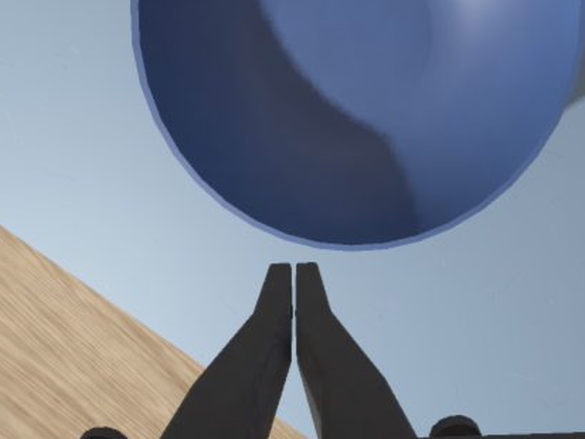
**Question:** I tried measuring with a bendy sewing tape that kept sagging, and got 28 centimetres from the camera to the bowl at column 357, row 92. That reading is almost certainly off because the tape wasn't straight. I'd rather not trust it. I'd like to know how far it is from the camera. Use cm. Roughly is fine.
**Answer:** The camera is 25 centimetres from the bowl at column 357, row 92.

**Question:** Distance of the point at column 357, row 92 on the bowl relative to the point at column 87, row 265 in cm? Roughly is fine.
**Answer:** I get 17 centimetres.

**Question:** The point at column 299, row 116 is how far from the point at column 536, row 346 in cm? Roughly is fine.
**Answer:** They're about 19 centimetres apart.

